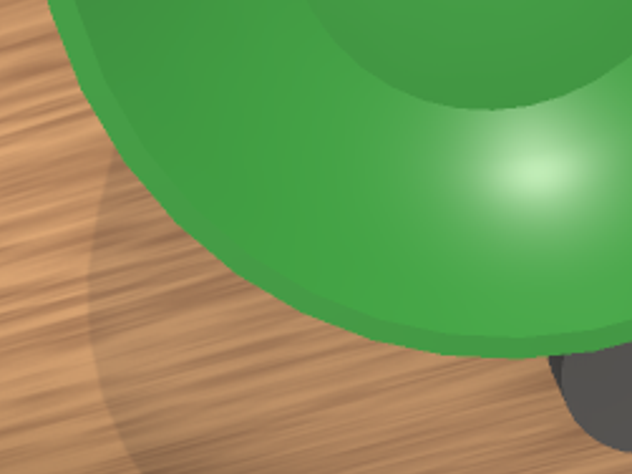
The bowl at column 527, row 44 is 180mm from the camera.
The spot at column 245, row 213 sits 162mm from the camera.
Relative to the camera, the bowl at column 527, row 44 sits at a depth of 180mm.
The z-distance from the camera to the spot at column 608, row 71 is 181mm.
